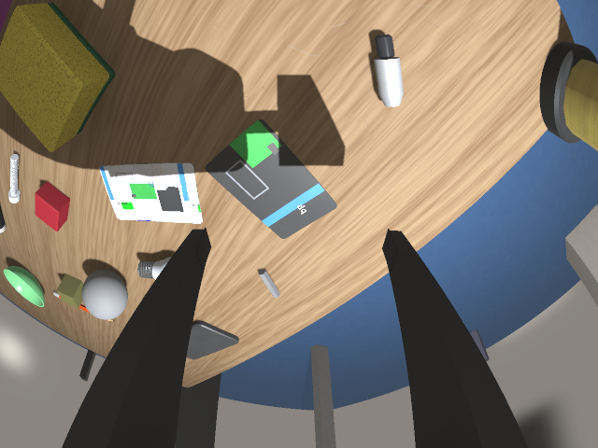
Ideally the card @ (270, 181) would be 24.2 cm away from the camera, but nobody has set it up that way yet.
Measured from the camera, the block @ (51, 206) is 15.3 cm away.
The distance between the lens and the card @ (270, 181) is 17.4 cm.
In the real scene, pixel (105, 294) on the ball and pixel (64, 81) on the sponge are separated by 20.4 cm, point to point.
